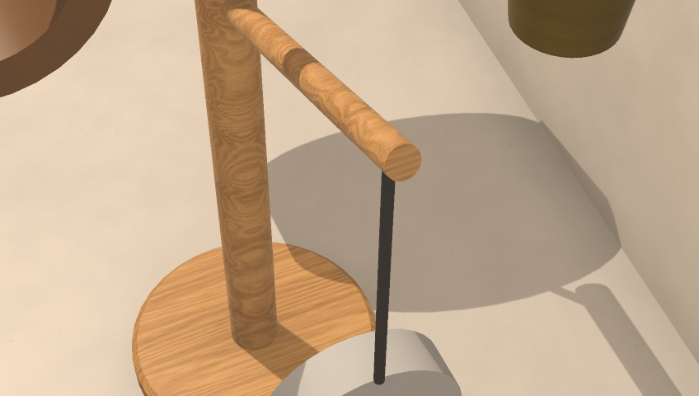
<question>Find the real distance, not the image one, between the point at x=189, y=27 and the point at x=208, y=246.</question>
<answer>18.6cm</answer>
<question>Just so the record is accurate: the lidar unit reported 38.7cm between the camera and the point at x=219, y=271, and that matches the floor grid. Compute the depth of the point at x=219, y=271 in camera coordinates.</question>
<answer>38.7cm</answer>
